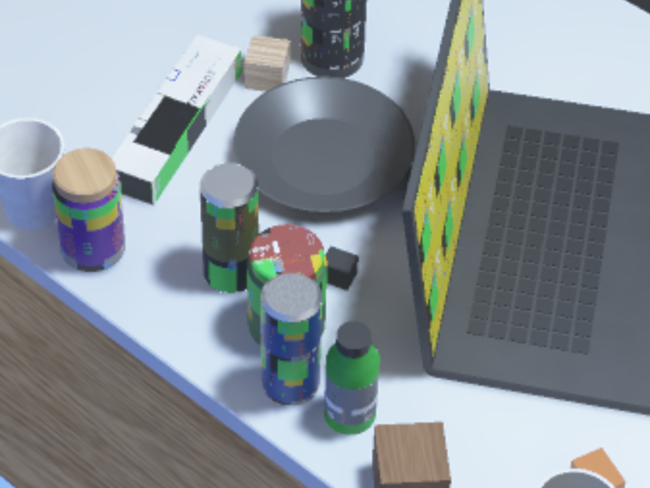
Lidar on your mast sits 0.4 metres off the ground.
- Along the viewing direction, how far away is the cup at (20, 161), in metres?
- The depth is 1.9 metres.
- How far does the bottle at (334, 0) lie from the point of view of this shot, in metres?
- I'd say 1.95 metres.
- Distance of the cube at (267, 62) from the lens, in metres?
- Somewhere near 2 metres.
